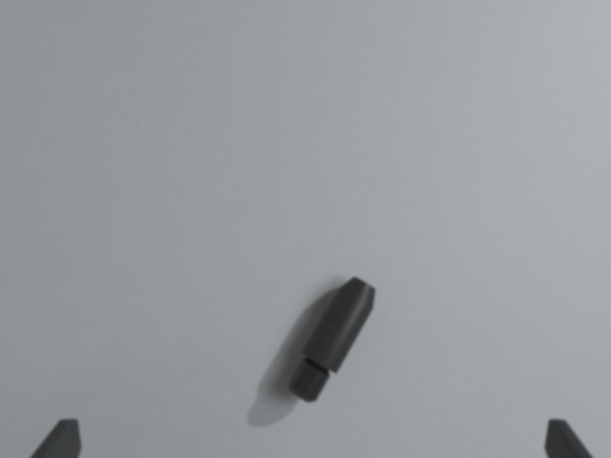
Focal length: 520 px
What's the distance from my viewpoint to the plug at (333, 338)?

7.5 inches

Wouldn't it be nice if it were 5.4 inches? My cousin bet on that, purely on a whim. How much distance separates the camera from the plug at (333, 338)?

7.5 inches

